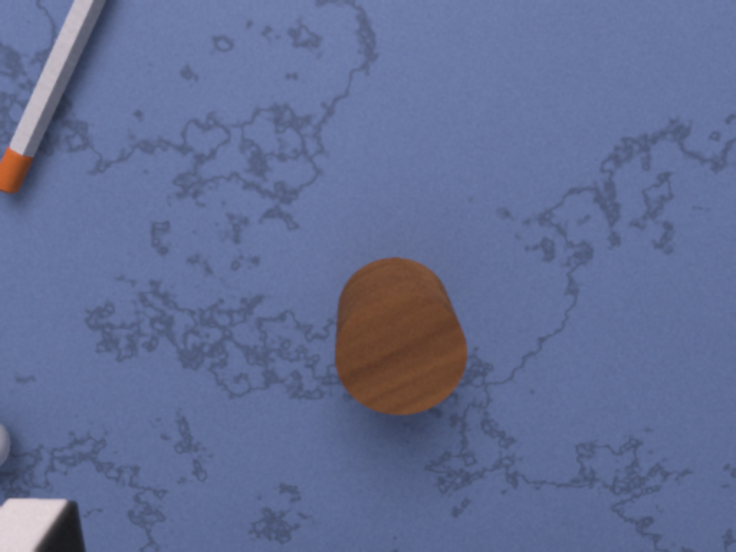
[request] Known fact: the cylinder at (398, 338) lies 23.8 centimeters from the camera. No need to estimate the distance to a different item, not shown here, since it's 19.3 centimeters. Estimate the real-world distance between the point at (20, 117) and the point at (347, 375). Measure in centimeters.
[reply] From the point at (20, 117) to the point at (347, 375) it is 16.6 centimeters.
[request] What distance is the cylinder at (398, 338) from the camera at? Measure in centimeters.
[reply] Measured from the camera, the cylinder at (398, 338) is 23.8 centimeters away.
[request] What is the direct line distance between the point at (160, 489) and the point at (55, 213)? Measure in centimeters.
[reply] The Euclidean distance from the point at (160, 489) to the point at (55, 213) measures 14.1 centimeters.
